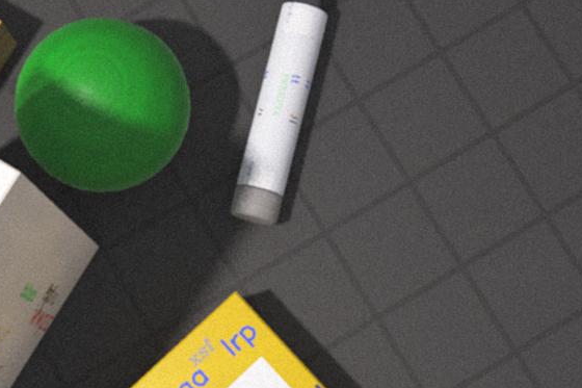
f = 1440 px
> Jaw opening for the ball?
65 mm
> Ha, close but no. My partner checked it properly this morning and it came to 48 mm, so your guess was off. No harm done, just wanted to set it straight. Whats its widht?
48 mm
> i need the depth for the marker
420 mm
